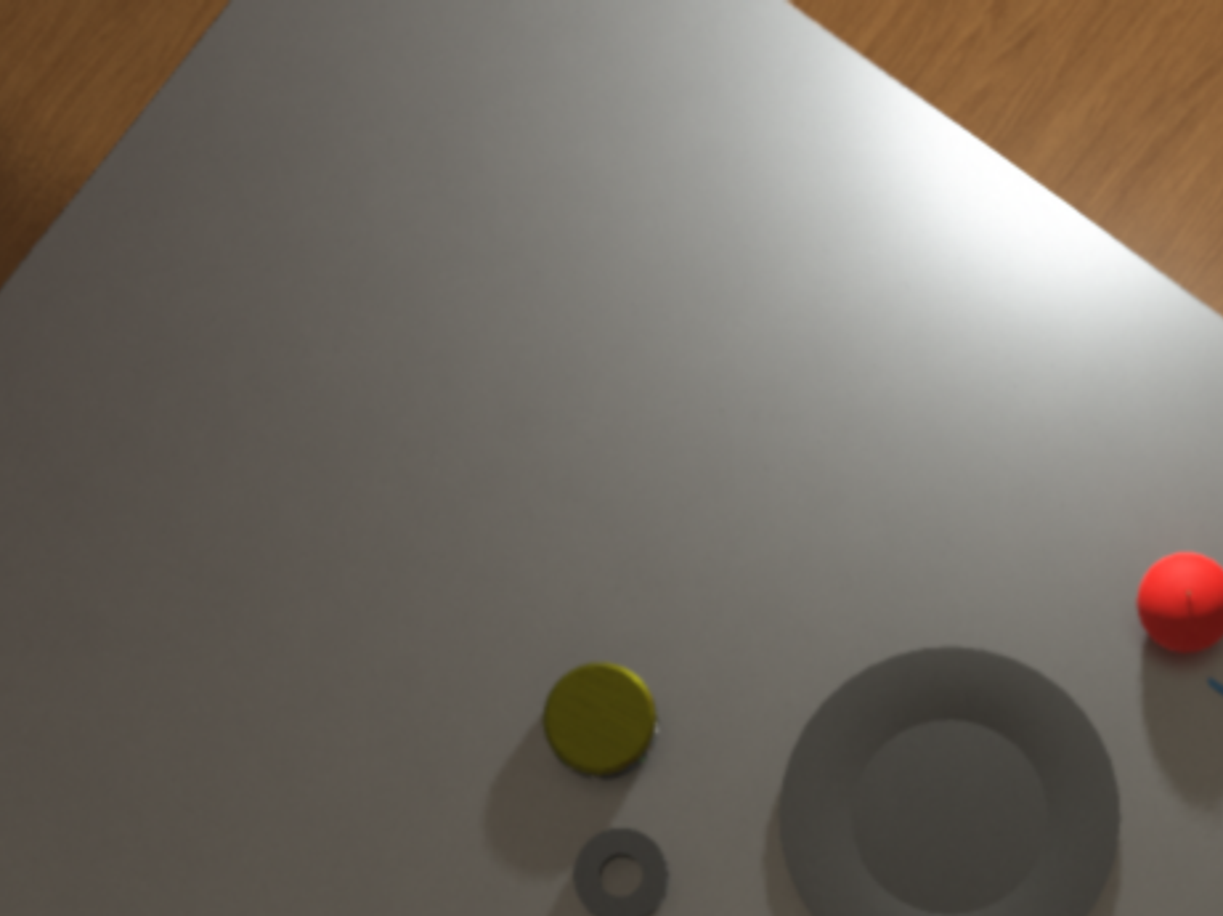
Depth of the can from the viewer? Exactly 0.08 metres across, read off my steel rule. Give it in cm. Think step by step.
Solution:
Real span = 8.0 cm (as stated)
Edge pixels: (545, 720), (656, 720)
Span in pixels = 656 − 545 = 111 px
Focal length ≈ 4890 px
Distance from the camera = focal length × real span ÷ span in pixels = 4890 × 8.0 ÷ 111 = 352.4 cm
